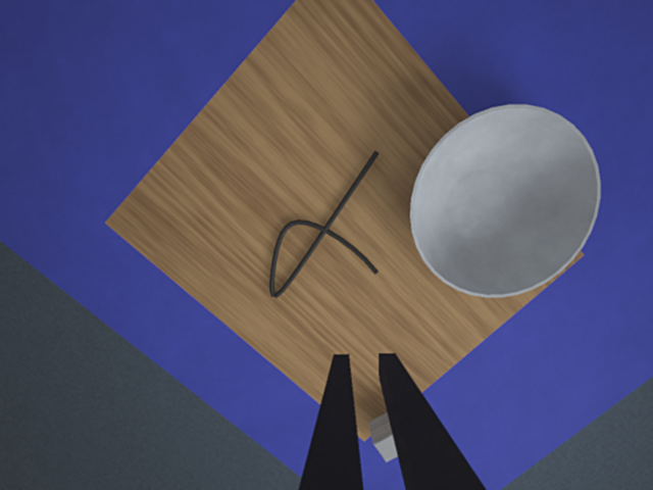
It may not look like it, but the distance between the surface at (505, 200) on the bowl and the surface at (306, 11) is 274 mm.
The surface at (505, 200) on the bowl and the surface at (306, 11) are 274 mm apart.
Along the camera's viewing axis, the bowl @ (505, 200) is 305 mm out.
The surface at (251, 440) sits 1211 mm from the camera.
